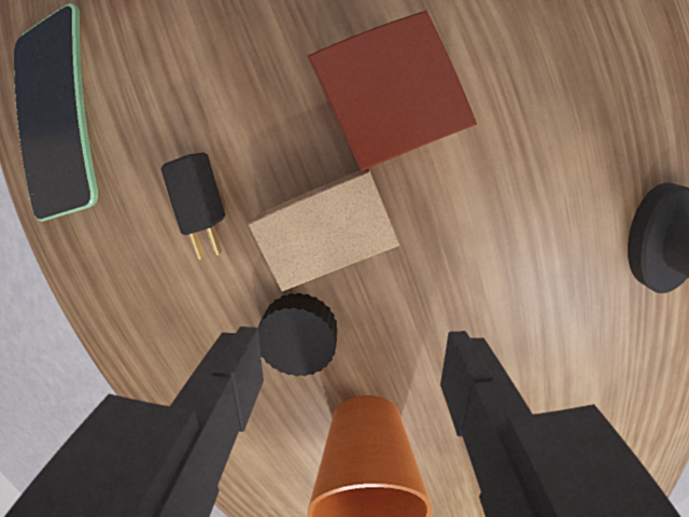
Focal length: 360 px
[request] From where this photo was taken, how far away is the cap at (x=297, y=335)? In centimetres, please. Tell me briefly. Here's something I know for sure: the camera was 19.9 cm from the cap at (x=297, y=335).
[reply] Depth: 19.9 cm.
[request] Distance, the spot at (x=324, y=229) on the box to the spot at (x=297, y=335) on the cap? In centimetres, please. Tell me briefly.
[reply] Straight line: 6.6 cm.
